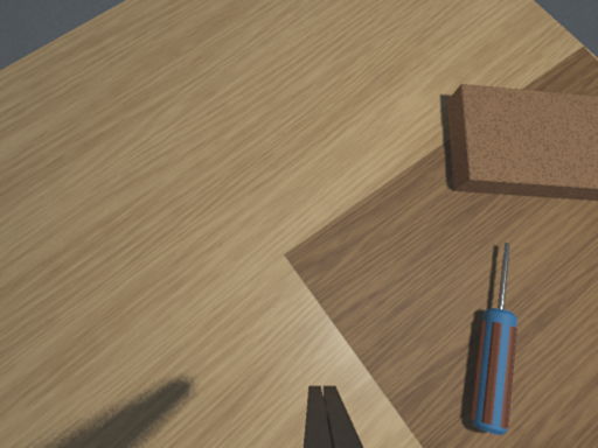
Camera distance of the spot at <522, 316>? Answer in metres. 0.287m.
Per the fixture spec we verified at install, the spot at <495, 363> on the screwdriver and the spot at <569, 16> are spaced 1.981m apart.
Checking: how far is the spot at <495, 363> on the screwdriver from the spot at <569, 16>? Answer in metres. 1.981m.
